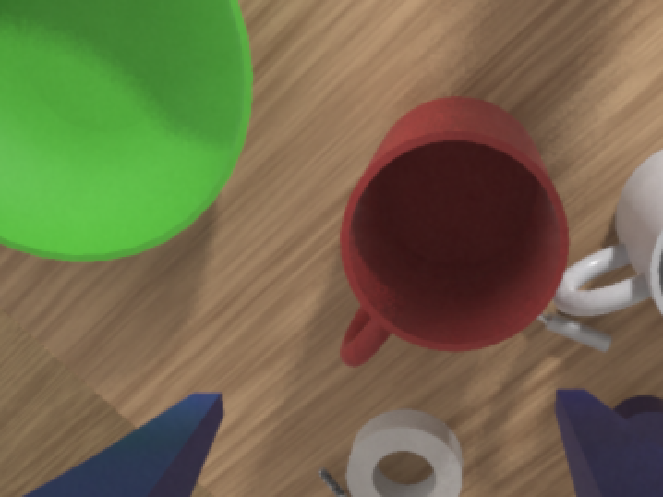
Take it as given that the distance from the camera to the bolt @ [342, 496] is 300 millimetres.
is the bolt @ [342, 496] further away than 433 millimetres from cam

No.

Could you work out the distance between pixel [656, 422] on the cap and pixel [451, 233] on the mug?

I get 96 millimetres.

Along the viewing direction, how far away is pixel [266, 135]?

270 millimetres.

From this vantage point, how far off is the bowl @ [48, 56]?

Depth: 271 millimetres.

